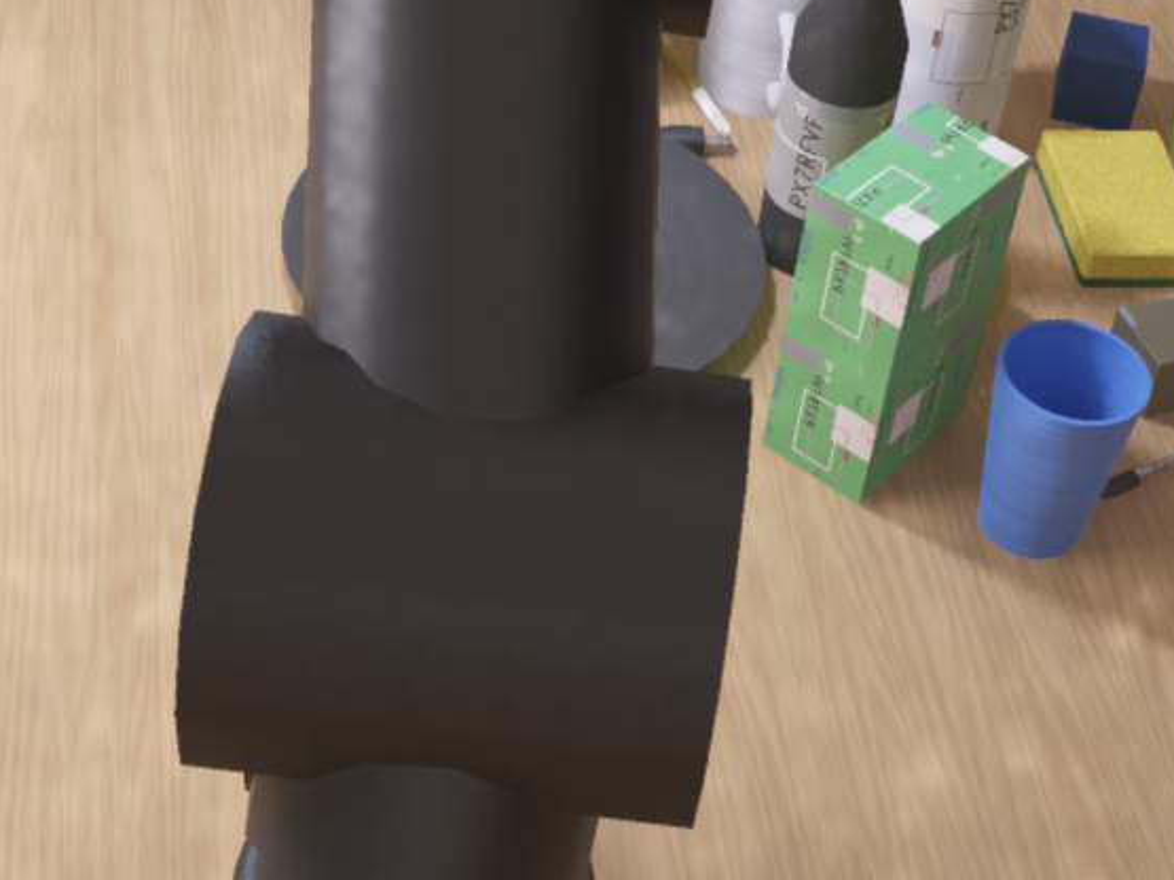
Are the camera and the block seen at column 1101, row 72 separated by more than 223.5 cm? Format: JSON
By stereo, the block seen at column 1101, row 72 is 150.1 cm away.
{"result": false}
